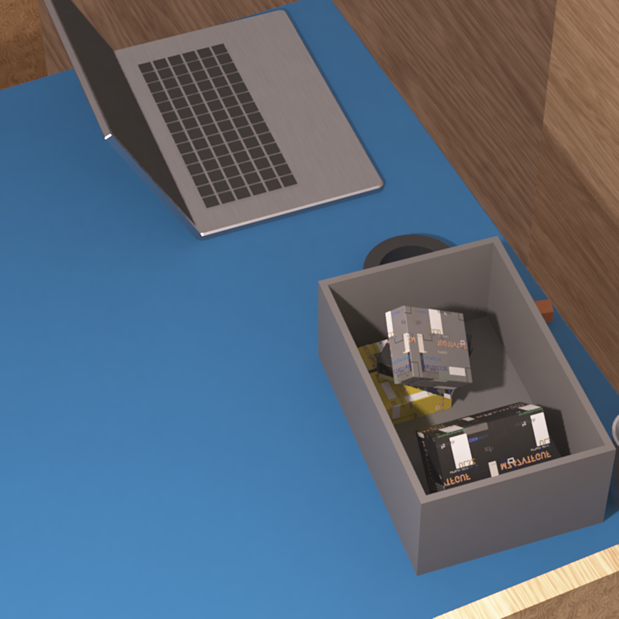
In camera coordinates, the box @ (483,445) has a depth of 1.98 meters.
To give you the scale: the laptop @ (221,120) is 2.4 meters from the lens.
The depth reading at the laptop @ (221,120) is 2.4 meters.
